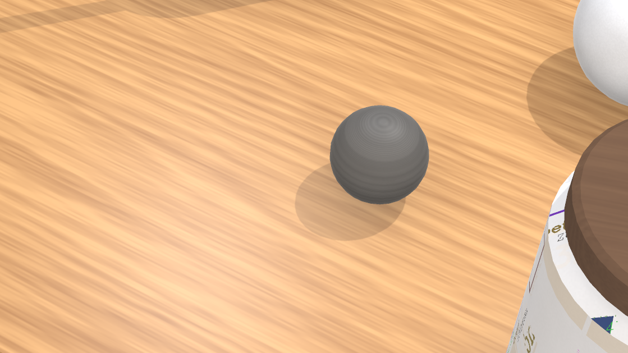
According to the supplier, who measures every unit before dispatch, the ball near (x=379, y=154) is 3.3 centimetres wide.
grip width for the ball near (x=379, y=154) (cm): 3.3
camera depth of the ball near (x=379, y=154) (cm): 39.9
